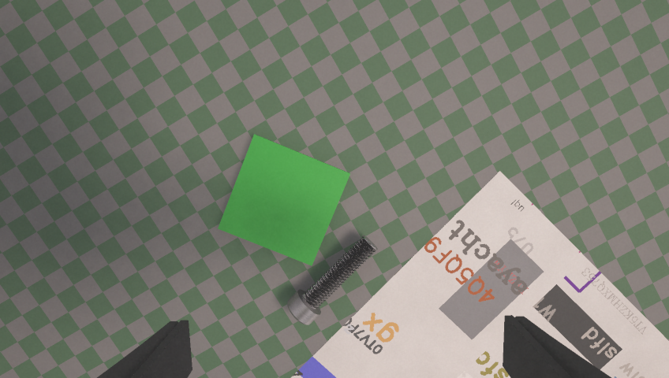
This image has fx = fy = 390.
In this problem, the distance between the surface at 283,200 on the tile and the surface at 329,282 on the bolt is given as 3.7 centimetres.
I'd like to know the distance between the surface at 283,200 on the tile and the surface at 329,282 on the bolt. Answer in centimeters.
I'll go with the given 3.7 cm.
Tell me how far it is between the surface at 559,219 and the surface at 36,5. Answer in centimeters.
22.2 cm
